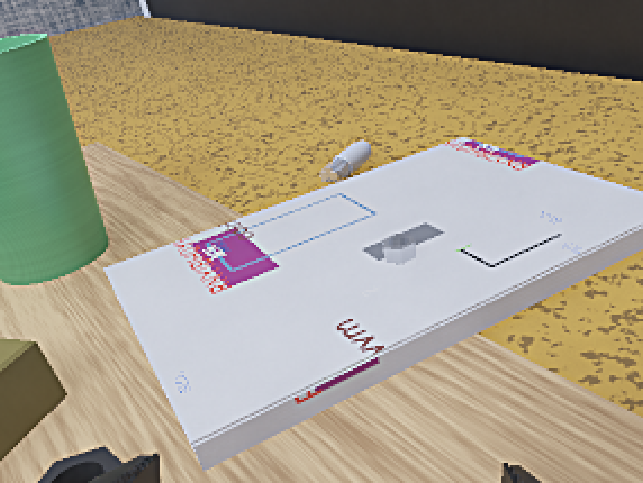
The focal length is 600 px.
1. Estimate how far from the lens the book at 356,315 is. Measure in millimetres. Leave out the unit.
217
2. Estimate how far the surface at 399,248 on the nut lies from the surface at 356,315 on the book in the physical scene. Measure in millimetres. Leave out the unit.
40
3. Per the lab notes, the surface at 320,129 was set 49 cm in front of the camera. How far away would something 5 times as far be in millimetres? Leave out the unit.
2450
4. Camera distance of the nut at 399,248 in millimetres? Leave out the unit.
245
